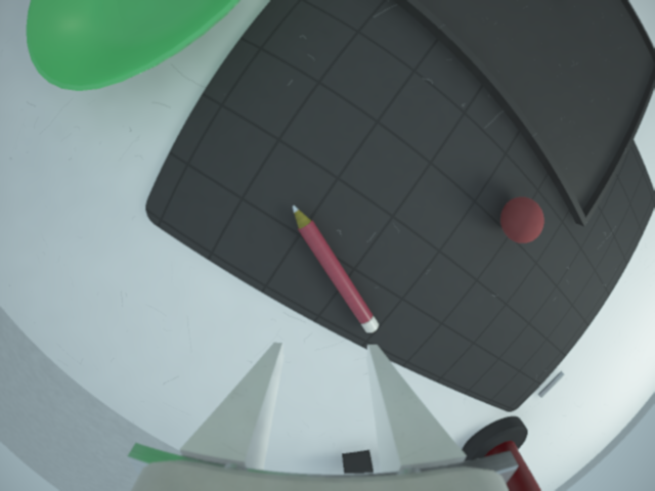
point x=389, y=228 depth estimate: 19 cm
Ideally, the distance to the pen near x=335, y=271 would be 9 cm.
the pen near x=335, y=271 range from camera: 19 cm
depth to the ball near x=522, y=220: 17 cm
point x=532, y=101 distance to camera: 17 cm
